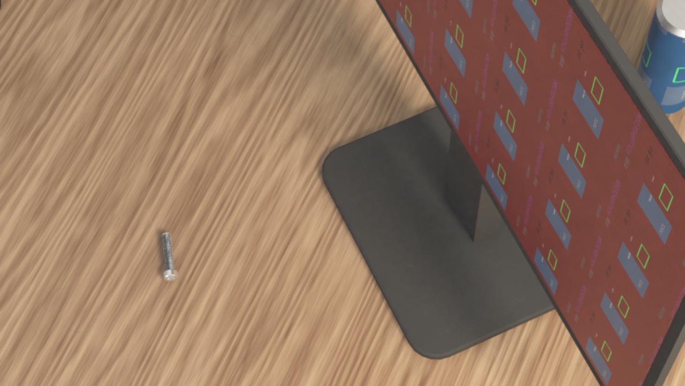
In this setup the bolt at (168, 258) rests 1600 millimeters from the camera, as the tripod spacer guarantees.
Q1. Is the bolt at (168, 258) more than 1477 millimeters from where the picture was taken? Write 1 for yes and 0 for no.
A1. 1

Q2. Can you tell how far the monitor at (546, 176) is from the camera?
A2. 1259 millimeters

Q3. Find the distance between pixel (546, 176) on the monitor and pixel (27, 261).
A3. 621 millimeters

